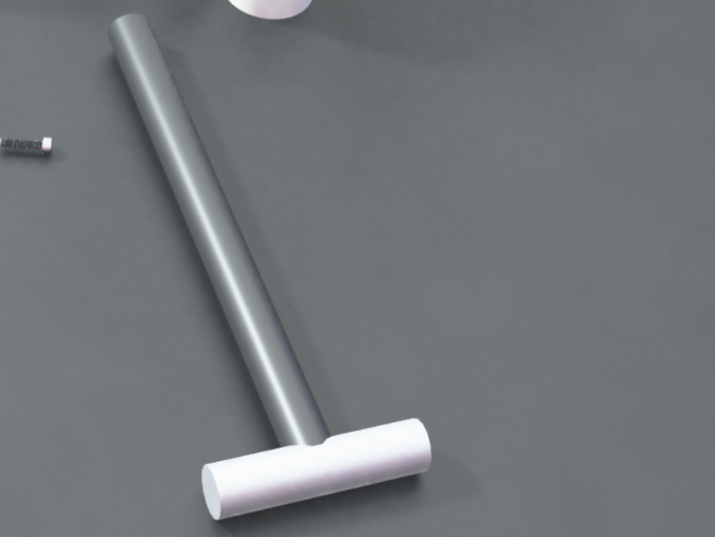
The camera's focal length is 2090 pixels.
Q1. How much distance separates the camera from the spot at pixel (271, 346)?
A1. 41.2 in

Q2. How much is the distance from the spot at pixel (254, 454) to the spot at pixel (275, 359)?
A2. 2.2 in

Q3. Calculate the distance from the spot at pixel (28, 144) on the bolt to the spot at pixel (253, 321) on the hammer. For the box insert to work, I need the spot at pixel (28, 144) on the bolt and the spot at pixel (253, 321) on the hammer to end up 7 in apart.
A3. 6.9 in

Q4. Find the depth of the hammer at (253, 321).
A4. 41.6 in

